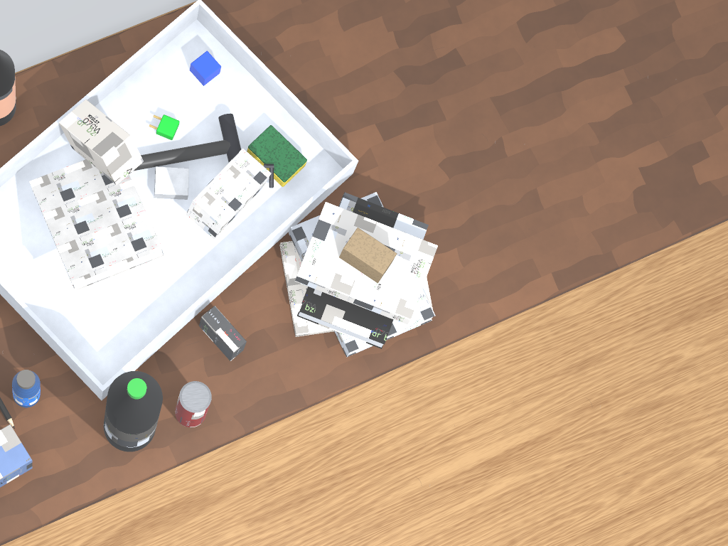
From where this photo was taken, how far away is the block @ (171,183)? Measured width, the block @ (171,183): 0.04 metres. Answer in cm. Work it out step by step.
Real size = 4.0 cm (given)
Endpoints: (155, 182), (188, 184)
Apparent size = sqrt((188 - 155)**2 + (184 - 182)**2) = 33 px
Focal length ~ 2260 px
Distance from the camera = focal length * real size / apparent size = 2260 * 4.0 / 33 = 273.9 cm
